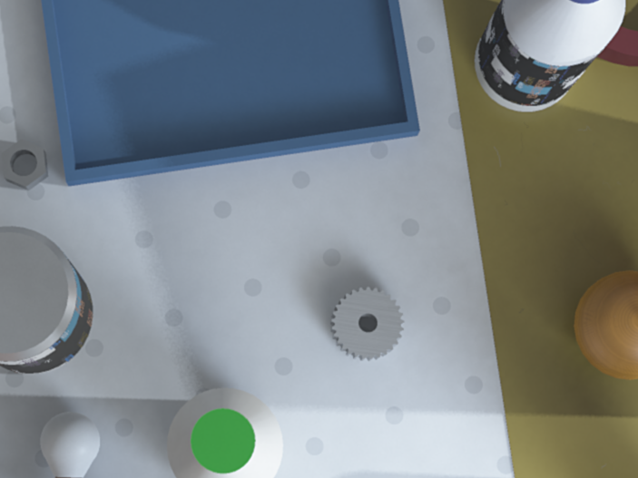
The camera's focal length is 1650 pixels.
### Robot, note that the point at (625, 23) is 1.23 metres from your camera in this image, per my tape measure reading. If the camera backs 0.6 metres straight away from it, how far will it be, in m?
1.83 metres.

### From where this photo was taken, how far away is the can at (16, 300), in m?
1.048 metres.

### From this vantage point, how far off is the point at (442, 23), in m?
1.225 metres.

